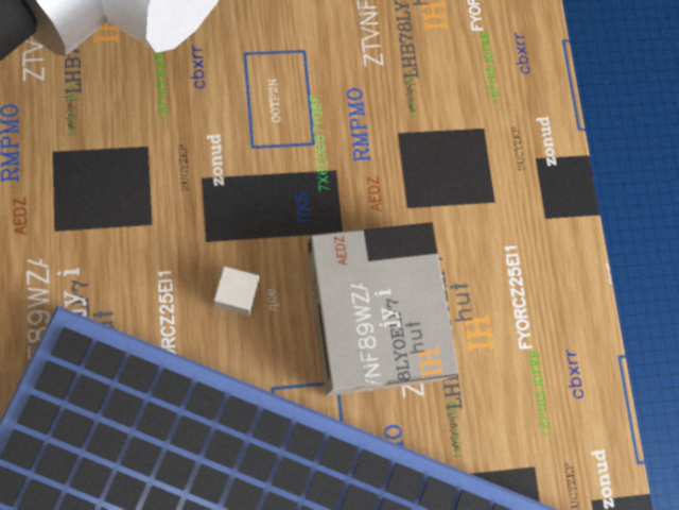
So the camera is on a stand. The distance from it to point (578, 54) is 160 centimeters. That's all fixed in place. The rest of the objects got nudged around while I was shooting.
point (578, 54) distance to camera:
160 centimeters
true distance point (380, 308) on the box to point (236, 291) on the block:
7.8 centimeters
